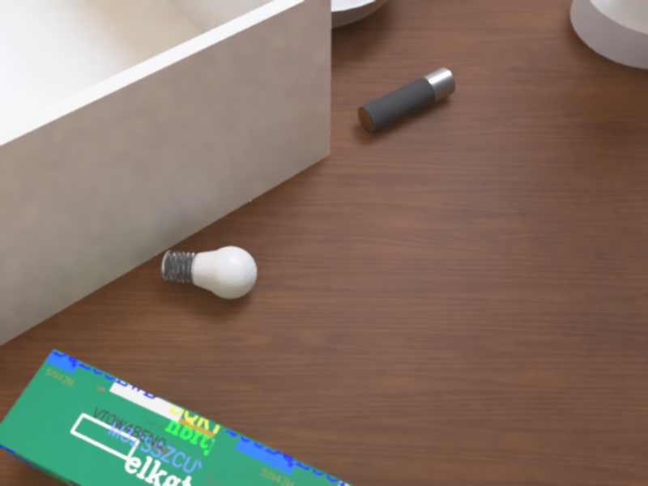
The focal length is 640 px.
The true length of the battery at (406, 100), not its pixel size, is 6.7 cm.
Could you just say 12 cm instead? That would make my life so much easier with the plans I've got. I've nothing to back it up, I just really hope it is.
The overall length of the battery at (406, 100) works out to 6.7 cm.
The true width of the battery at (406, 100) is 1.7 cm.
